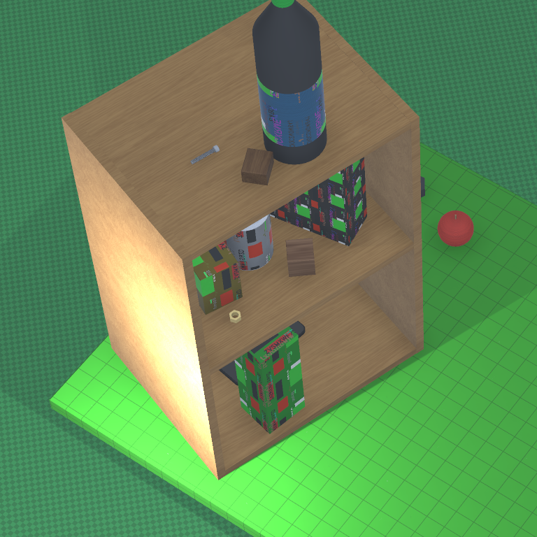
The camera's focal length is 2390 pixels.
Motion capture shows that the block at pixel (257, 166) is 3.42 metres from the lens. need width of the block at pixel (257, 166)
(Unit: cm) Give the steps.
Distance from the camera = 342.0 cm (as stated)
Edge pixels: (242, 164), (271, 168)
Size in pixels = √((271 − 242)² + (168 − 164)²) = 29 px
Actual size = distance from the camera × size in pixels ÷ focal length = 342.0 × 29 ÷ 2390 = 4.1 cm
